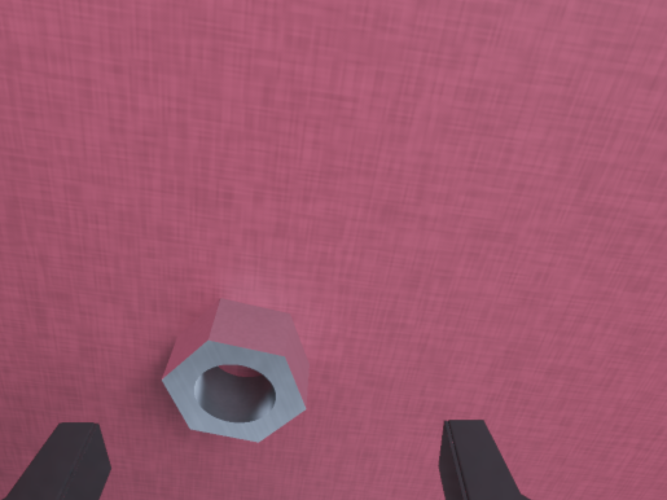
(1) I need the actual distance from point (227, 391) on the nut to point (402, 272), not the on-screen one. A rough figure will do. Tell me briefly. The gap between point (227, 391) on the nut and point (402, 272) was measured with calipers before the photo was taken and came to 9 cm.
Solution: 9 cm
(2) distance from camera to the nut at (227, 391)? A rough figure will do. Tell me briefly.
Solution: It's 24 cm away.
